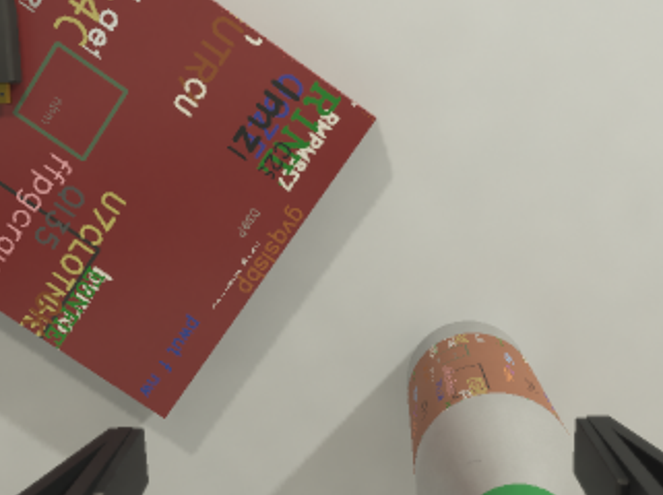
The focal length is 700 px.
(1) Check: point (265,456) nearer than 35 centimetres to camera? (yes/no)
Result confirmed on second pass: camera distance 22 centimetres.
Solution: Yes
